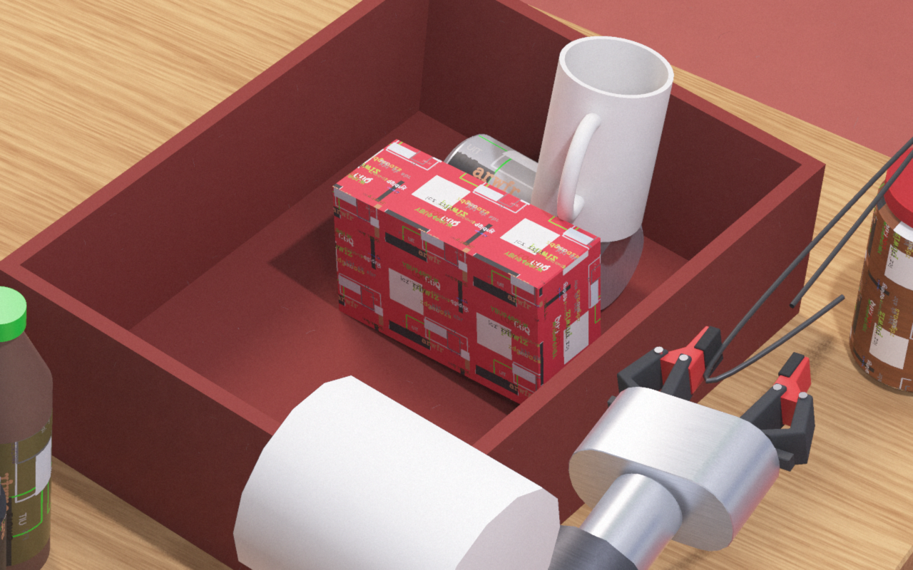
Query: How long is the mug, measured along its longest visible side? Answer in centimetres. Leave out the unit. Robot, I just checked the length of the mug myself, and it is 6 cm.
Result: 6
